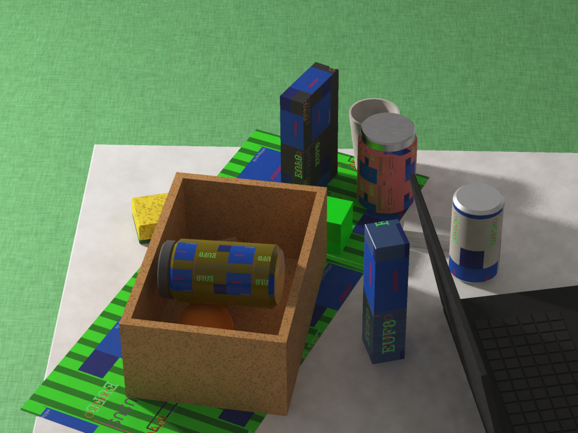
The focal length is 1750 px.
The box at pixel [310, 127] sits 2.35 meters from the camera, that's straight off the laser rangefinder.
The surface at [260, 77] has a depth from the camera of 3.81 meters.
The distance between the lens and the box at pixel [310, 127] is 2.35 meters.
